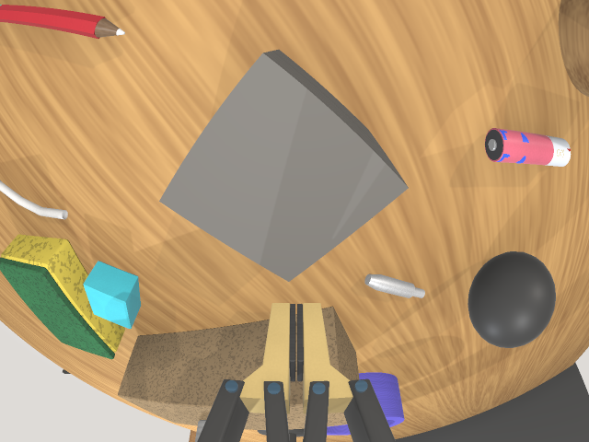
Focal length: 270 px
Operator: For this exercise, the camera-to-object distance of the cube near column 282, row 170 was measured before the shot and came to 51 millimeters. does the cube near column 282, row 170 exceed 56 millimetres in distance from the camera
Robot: Nope.
